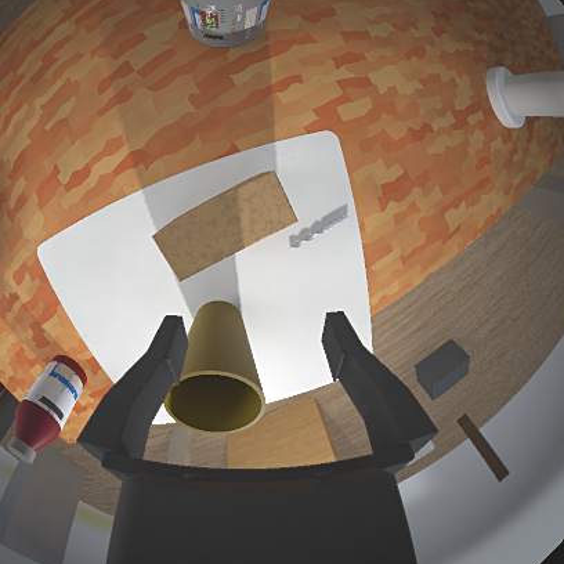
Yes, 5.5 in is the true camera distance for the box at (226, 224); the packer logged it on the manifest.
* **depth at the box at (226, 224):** 5.5 in
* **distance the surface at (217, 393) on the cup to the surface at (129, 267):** 5.4 in
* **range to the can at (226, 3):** 3.2 in
